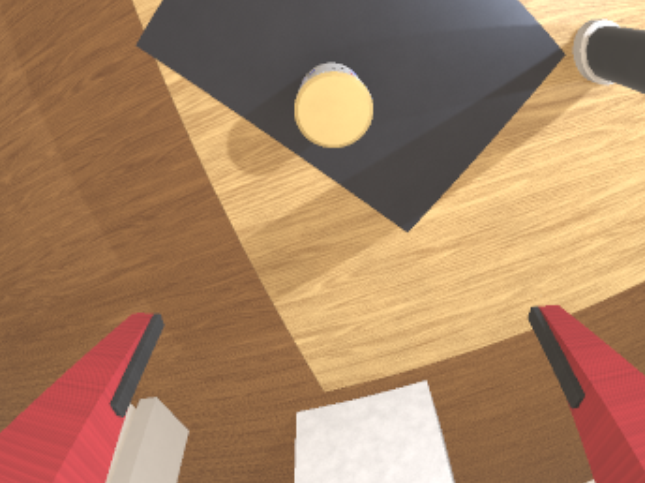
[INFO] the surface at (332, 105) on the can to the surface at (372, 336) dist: 0.408 metres
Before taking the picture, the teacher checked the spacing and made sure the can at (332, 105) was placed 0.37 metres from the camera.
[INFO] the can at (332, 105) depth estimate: 0.37 metres
